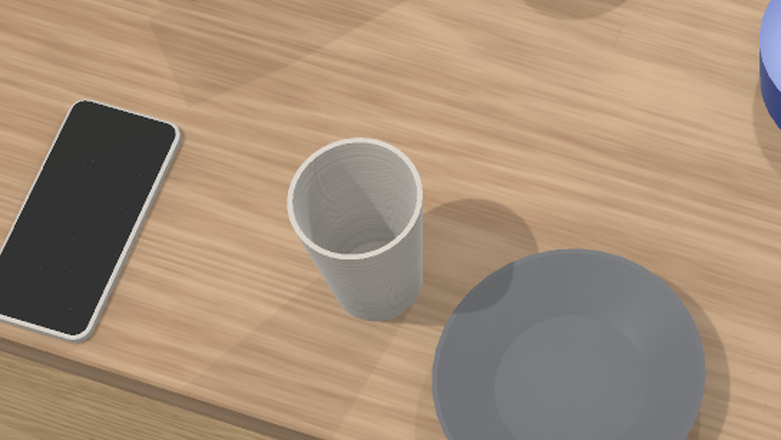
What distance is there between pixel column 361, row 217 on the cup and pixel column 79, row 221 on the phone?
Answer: 0.17 meters
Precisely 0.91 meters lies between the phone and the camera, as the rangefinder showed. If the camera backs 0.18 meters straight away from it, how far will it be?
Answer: 1.09 meters
